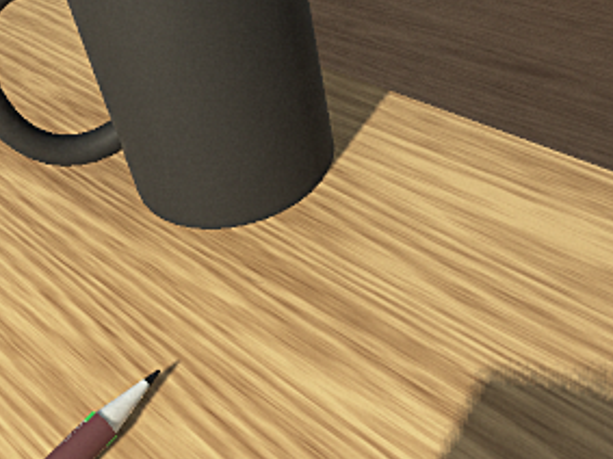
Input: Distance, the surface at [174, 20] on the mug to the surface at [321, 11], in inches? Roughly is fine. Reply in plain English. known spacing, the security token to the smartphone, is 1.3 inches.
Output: Approximately 78 inches.
